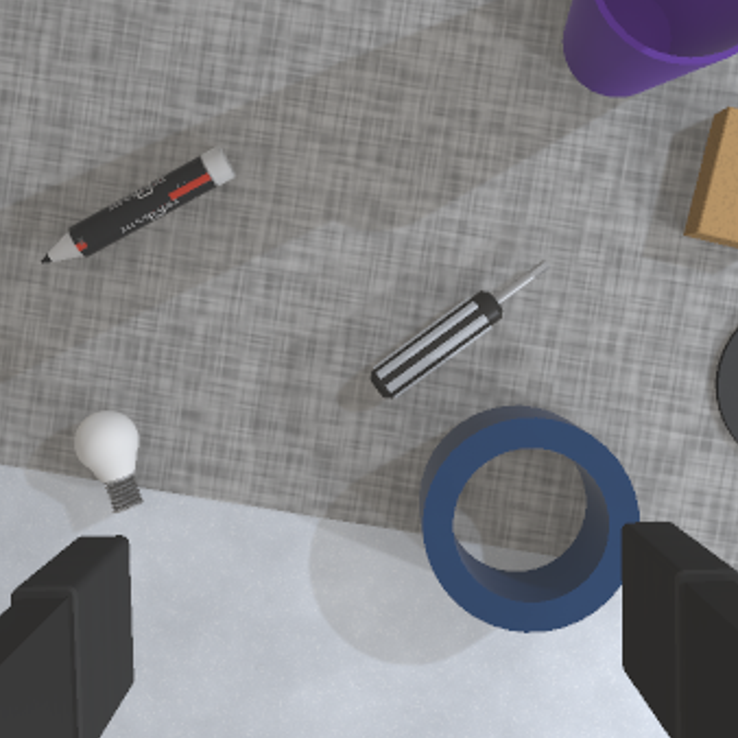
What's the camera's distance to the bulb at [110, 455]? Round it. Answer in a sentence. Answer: The bulb at [110, 455] sits about 17 in away.
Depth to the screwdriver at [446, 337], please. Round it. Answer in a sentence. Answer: That's 17 in.
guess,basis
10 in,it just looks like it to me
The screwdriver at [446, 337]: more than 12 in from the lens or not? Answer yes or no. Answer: Yes
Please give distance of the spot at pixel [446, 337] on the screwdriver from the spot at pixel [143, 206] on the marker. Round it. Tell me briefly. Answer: About 7 in.
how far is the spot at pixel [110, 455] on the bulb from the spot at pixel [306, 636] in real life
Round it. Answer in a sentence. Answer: It's about 6 in.
